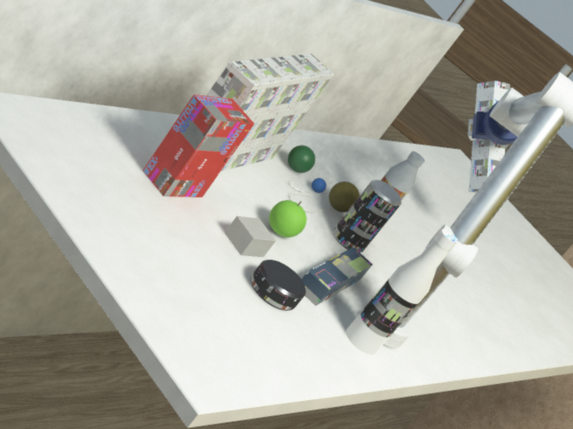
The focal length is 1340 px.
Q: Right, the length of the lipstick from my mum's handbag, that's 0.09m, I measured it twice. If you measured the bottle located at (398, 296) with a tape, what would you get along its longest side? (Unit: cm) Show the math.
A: Distance from the camera ≈ 206.7 cm
Edge pixels: (357, 347), (451, 233)
Size in the image = √((451 − 357)² + (347 − 233)²) = 148 px
Real size = distance from the camera × size in the image ÷ focal length = 206.7 × 148 ÷ 1340 = 22.8 cm
